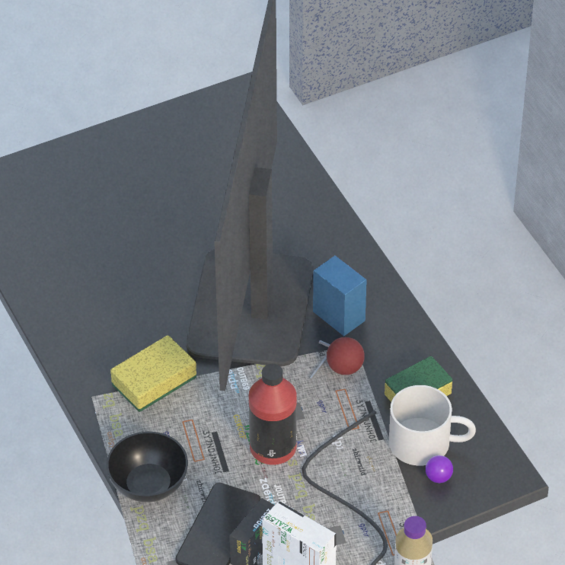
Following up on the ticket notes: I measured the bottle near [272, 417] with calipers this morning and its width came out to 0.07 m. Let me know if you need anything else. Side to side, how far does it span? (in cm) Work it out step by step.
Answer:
True size ≈ 7.0 cm, as given
So the width is 7.0 cm.
